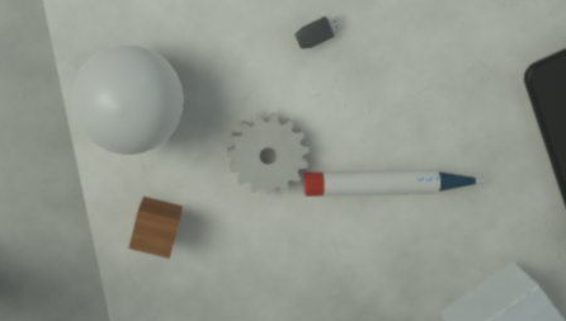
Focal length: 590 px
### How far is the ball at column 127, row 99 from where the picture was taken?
approx. 31.8 cm

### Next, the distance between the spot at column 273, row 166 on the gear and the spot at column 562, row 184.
approx. 20.1 cm

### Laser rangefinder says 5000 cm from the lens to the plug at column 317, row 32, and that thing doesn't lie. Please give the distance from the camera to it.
Roughly 37.7 cm. The 5000 cm figure must have the wrong number or unit.

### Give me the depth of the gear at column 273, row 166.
approx. 39.3 cm

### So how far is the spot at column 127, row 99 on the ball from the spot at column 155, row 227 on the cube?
approx. 9.9 cm

